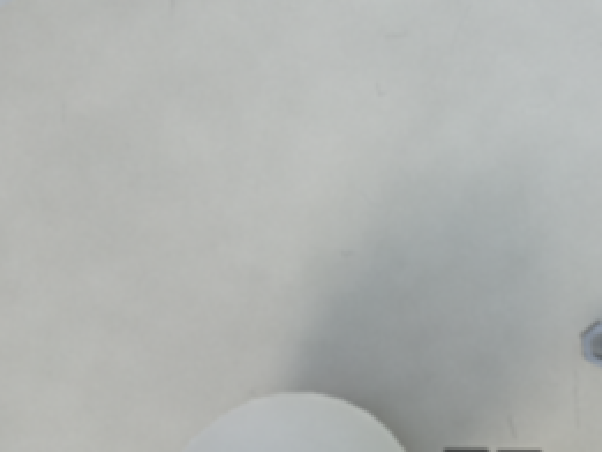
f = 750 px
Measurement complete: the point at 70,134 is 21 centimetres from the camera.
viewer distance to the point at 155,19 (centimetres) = 20.4
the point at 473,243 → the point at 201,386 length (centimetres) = 7.7
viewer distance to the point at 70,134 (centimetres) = 21
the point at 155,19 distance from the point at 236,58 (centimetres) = 2.4
